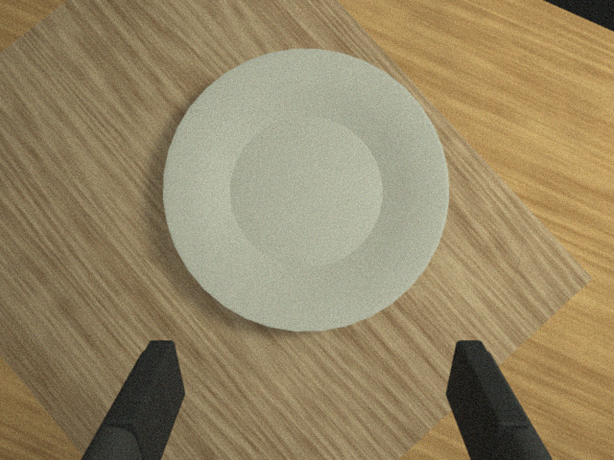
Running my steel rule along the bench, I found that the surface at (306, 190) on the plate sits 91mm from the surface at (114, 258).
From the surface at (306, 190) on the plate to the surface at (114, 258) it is 91mm.
